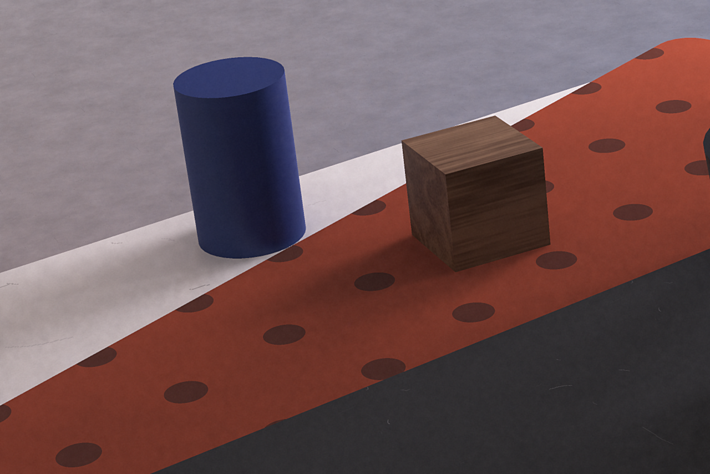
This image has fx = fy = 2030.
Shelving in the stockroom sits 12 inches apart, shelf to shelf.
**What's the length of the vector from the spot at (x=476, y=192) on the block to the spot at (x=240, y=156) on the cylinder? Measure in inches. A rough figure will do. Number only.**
4

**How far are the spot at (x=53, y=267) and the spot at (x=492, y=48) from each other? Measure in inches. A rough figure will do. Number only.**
113

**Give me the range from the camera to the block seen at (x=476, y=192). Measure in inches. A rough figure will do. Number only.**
31

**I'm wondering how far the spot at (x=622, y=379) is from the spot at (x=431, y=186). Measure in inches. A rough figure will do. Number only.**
6

